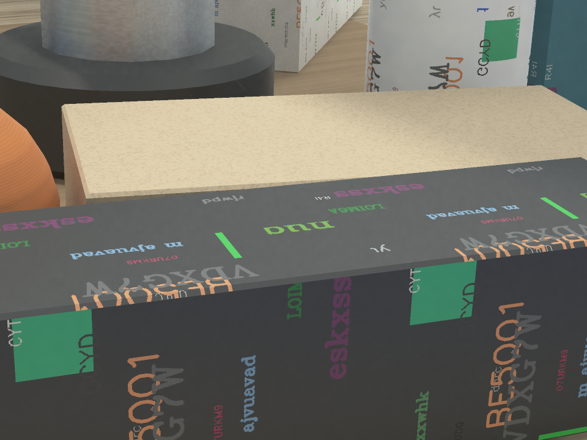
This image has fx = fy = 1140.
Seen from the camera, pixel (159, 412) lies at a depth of 19.2 cm.
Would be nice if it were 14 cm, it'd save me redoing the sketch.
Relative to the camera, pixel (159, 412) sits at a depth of 19.2 cm.
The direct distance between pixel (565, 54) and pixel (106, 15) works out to 16.2 cm.
